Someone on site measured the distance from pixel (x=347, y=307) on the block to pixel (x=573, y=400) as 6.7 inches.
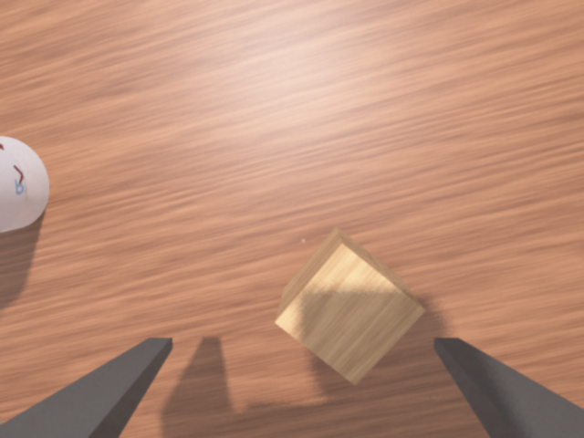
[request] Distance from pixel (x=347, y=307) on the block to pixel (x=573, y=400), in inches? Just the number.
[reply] 6.7
